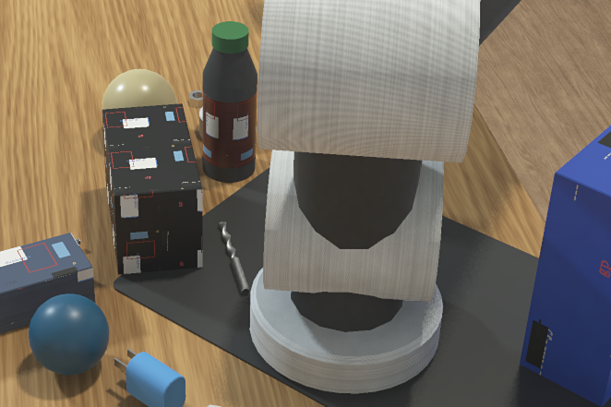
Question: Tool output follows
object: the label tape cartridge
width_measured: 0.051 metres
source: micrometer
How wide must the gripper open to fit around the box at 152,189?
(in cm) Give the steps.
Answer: Depth ≈ 100.3 cm
Opposite edges: (107, 192), (200, 183)
Span in the image = √((200 - 107)² + (192 - 183)²) = 93 px
Focal length ≈ 1330 px
Real span = depth · span in the image / focal length = 100.3 · 93 / 1330 = 7.0 cm
